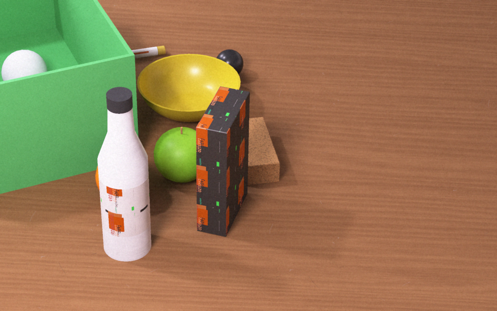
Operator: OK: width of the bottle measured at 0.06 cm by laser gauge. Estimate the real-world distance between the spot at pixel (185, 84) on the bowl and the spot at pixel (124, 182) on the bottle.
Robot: 0.4 meters
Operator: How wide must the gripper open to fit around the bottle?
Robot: I think there's been a mix-up: it looks like 0.06 meters, not 0.06 cm.
